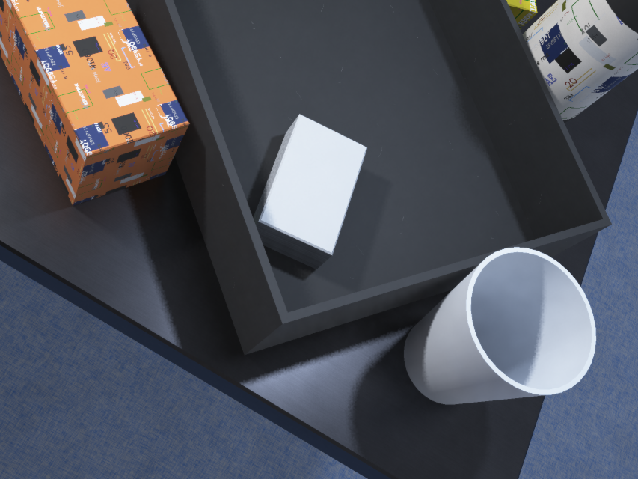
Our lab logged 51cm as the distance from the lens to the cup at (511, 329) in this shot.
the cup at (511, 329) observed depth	51cm
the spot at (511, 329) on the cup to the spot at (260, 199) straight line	17cm
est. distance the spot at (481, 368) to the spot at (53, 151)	26cm
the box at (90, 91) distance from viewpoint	43cm
